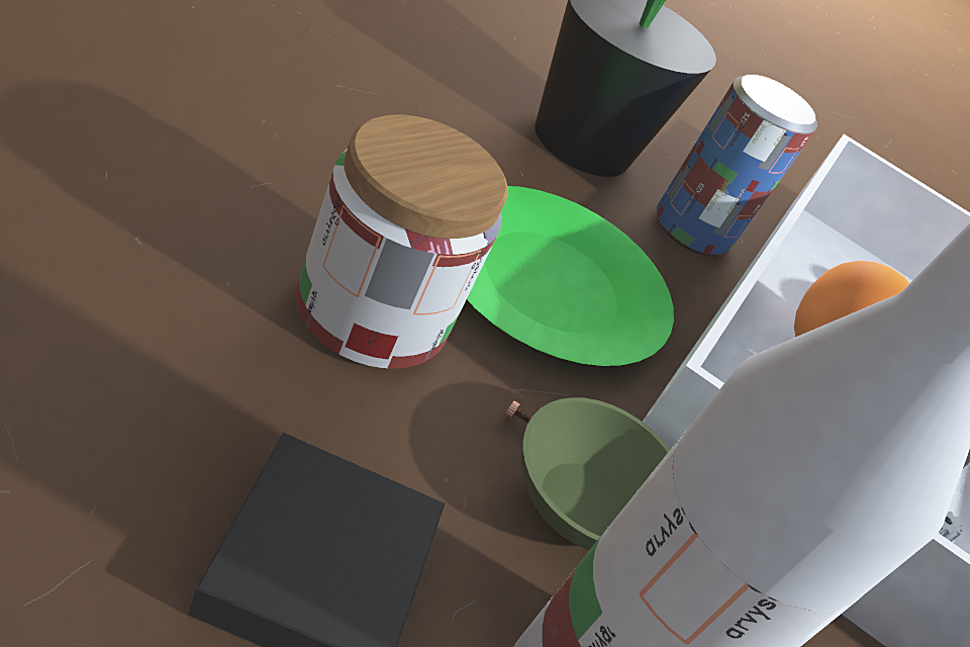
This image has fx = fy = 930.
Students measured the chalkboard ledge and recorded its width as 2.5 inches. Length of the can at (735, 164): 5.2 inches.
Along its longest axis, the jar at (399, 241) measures 5.2 inches.
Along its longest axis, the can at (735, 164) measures 5.2 inches.
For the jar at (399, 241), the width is 3.3 inches.
